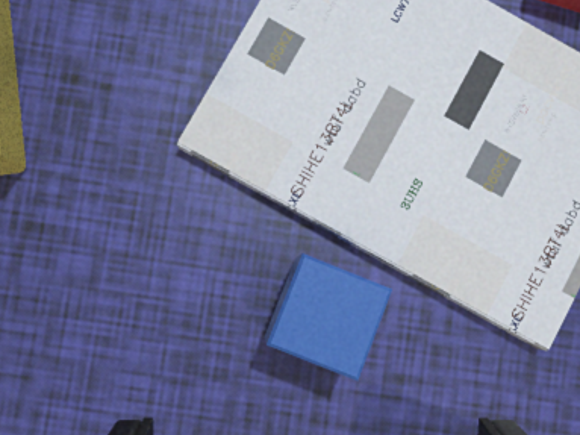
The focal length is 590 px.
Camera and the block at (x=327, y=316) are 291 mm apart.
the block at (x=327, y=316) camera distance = 291 mm
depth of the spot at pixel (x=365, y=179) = 338 mm
